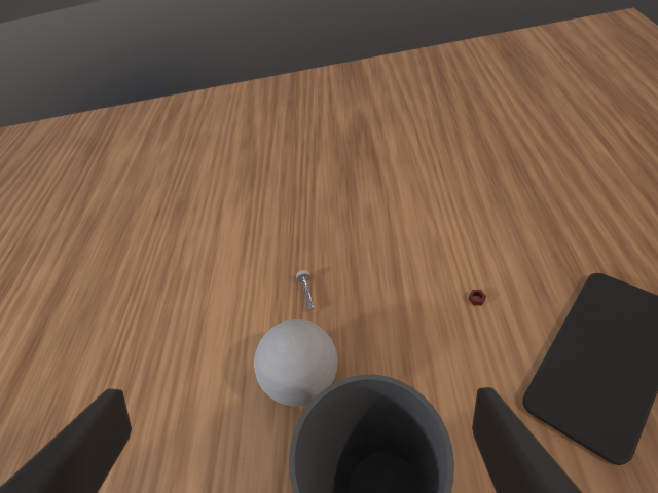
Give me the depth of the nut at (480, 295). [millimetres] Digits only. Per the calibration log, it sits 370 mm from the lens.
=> 370
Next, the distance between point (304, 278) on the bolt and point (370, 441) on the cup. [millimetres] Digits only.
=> 171
